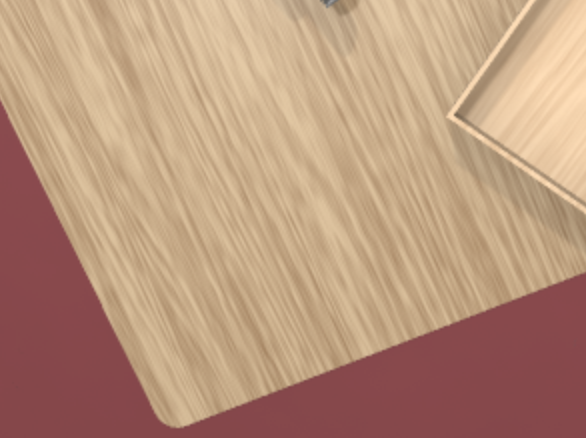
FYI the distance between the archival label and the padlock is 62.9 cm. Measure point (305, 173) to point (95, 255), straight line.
10.6 cm.
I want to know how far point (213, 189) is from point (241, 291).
4.8 cm.
